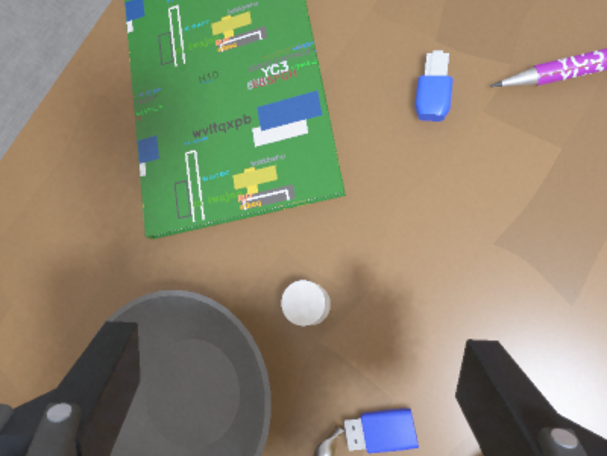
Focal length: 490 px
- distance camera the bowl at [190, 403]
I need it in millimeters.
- Roughly 277mm.
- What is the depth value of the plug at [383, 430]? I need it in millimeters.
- That's 249mm.
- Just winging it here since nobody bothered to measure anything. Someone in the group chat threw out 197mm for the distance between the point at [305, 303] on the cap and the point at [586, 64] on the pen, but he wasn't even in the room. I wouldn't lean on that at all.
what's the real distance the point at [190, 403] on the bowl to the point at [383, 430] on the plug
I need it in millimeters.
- approx 106mm
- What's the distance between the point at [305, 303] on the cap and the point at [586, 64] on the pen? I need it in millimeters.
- ~188mm
